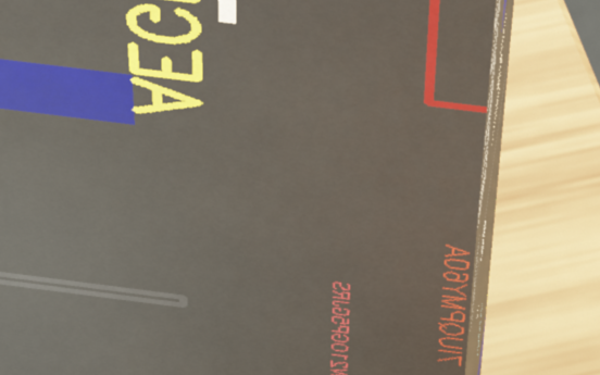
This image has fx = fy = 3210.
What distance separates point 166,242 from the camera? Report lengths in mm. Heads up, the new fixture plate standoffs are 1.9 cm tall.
502 mm.
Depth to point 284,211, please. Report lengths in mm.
491 mm.
